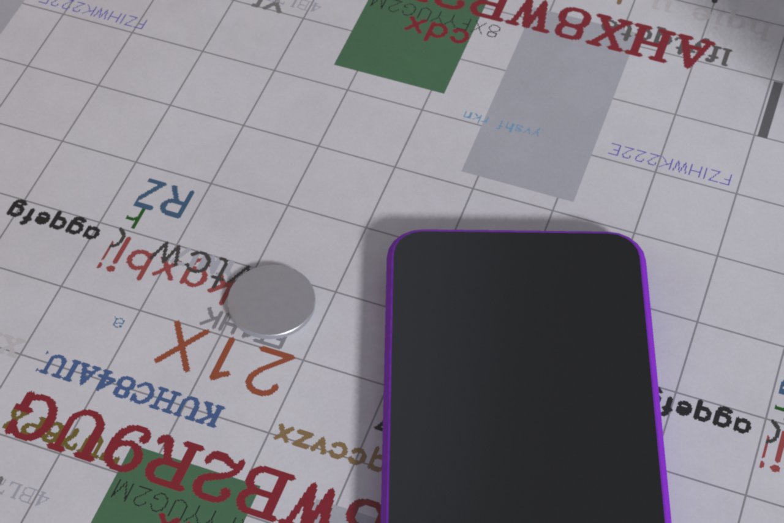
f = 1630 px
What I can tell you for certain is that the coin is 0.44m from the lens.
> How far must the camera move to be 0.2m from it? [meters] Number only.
0.24
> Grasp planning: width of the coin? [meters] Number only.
0.023
